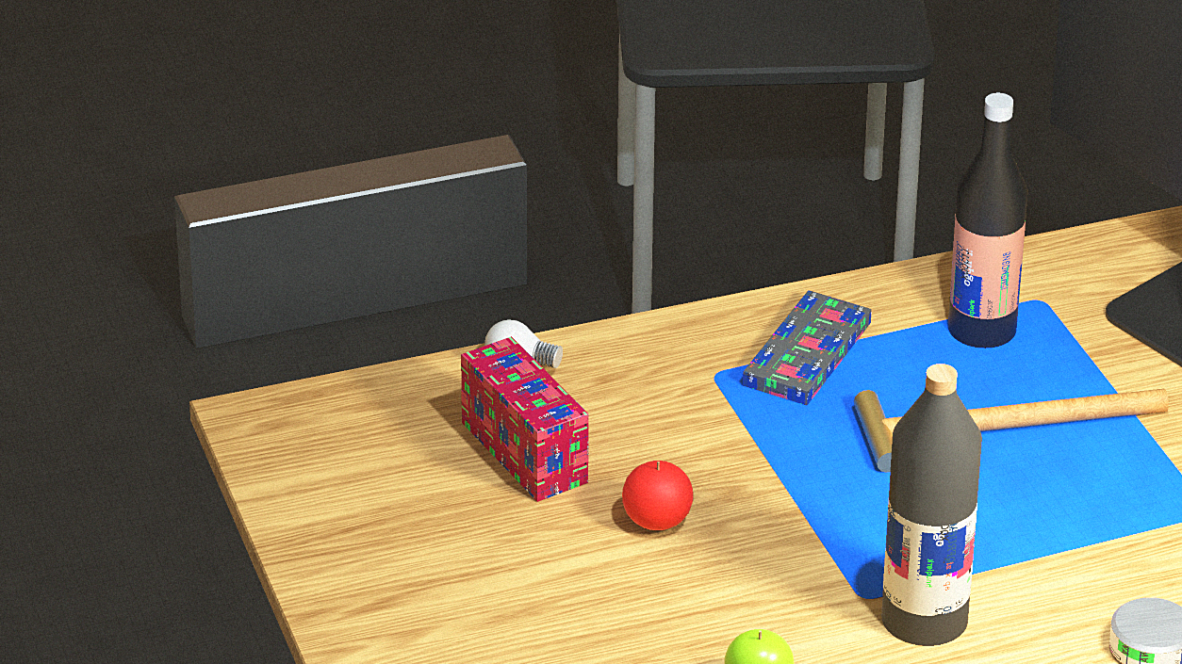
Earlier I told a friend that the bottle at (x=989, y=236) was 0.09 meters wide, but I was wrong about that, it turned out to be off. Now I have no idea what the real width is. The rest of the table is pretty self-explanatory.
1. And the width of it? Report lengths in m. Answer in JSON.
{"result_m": 0.08}
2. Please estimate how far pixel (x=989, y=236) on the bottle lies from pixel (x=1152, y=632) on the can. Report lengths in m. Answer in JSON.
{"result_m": 0.55}
